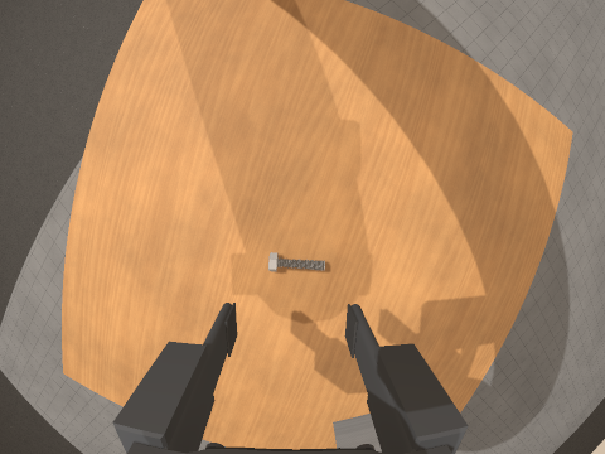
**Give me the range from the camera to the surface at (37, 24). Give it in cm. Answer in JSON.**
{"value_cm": 96.6}

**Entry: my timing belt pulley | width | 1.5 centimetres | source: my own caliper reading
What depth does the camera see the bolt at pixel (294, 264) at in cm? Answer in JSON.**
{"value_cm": 21.9}

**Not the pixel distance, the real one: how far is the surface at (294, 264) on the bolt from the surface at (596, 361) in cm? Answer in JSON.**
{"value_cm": 47.6}

